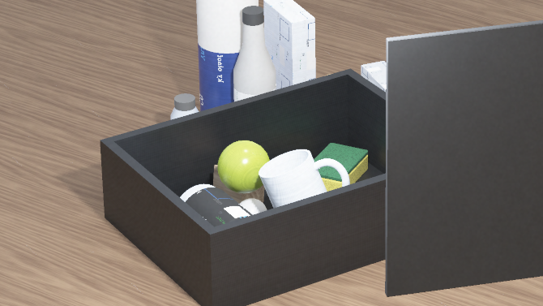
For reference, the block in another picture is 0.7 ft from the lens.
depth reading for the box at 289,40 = 10.7 ft.
